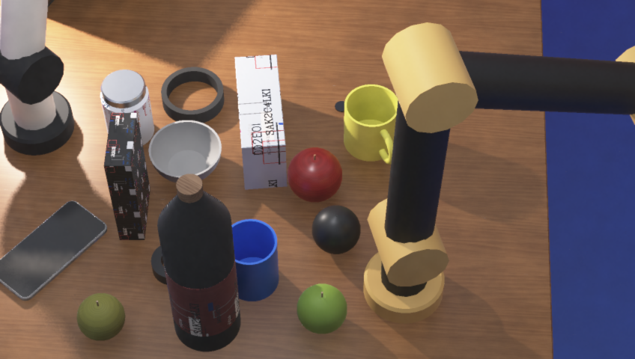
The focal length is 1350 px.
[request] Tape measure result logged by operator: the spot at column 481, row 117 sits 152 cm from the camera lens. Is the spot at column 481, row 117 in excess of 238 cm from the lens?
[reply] no
